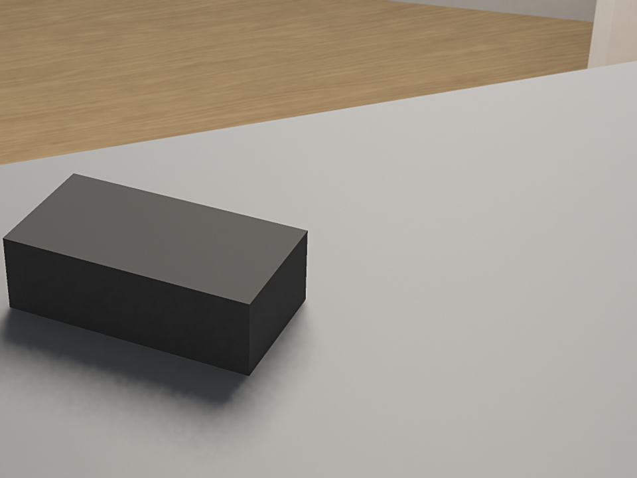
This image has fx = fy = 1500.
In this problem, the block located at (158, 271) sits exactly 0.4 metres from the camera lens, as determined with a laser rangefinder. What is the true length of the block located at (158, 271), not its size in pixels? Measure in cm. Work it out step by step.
Depth: about 40.0 cm, as given
Endpoints: (4, 236), (298, 308)
Size in the image = sqrt((298 - 4)^2 + (308 - 236)^2) = 303 px
Real size = depth * size in the image / focal length = 40.0 * 303 / 1500 = 8.1 cm
